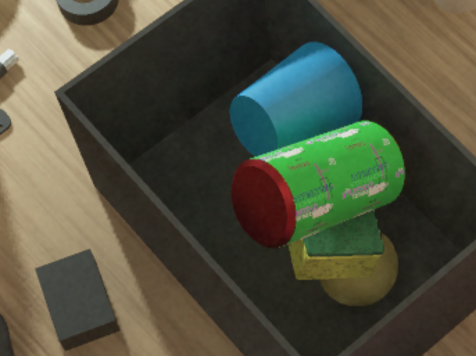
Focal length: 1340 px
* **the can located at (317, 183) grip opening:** 2.5 in
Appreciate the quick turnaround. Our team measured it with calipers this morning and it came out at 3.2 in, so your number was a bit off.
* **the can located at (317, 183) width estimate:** 3.2 in
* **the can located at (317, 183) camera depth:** 47.2 in
